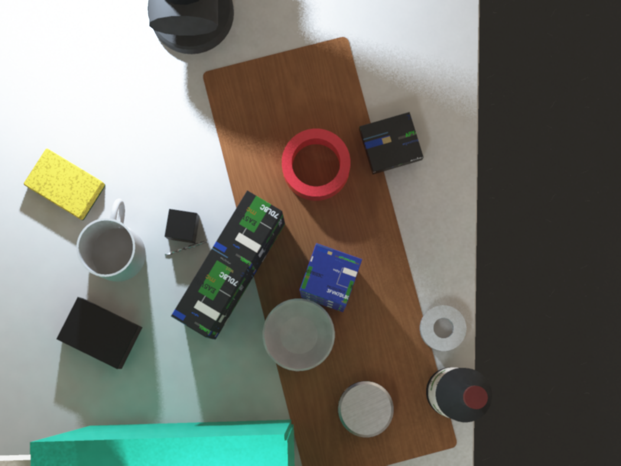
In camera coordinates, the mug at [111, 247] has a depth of 1.8 m.
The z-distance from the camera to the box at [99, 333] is 1.8 m.
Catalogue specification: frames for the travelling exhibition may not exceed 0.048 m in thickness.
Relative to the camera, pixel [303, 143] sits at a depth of 1.8 m.
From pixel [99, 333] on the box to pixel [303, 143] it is 0.4 m.
